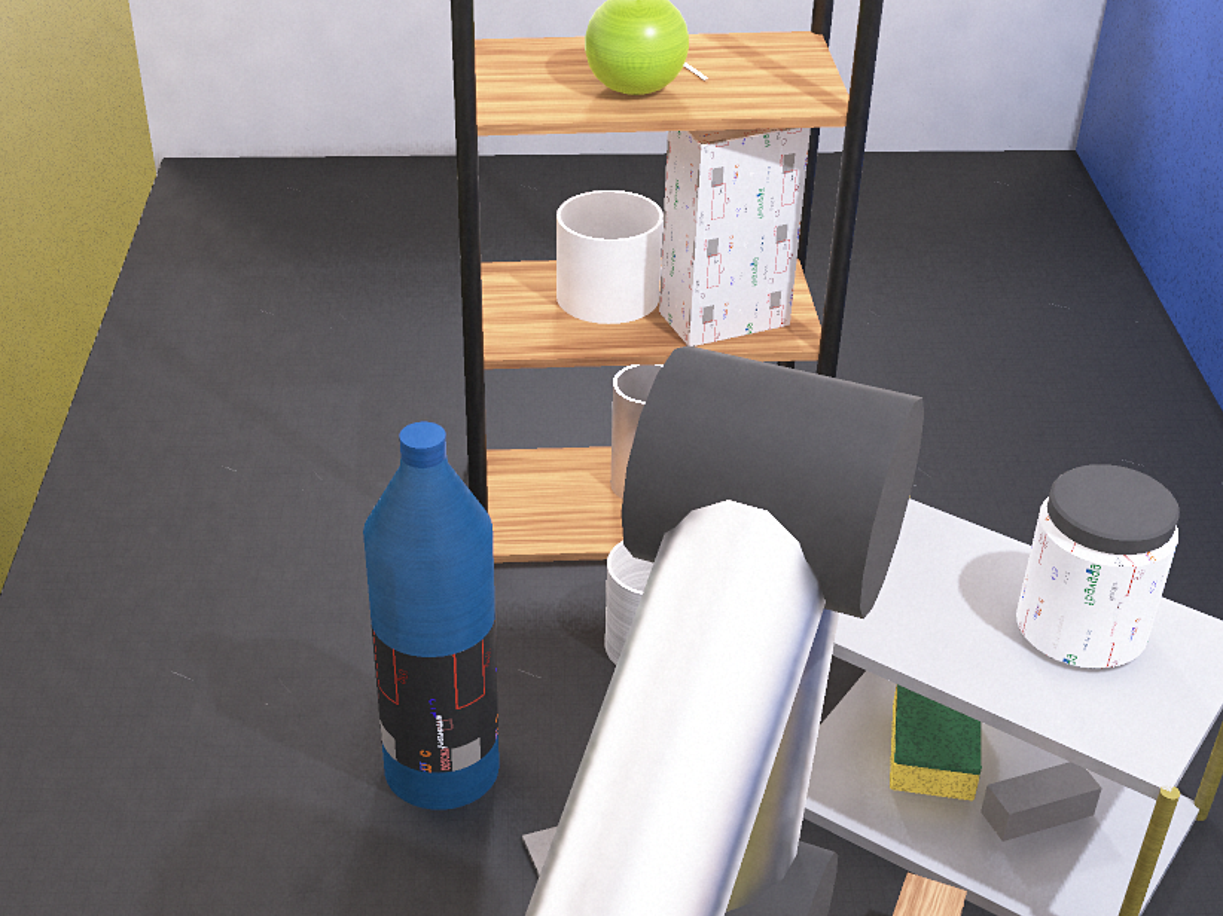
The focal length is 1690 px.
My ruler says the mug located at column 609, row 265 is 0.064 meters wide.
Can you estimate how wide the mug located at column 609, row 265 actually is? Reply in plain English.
0.064 meters wide.
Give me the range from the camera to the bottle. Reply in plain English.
The depth is 0.879 meters.
